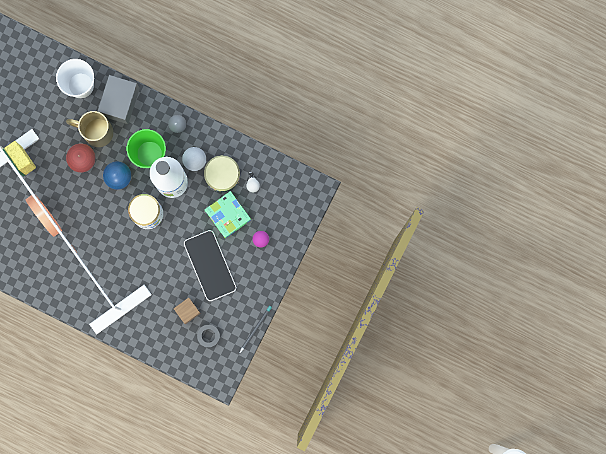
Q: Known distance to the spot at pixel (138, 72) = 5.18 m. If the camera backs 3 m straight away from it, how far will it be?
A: Going by the figure you gave, it's 8.18 m.
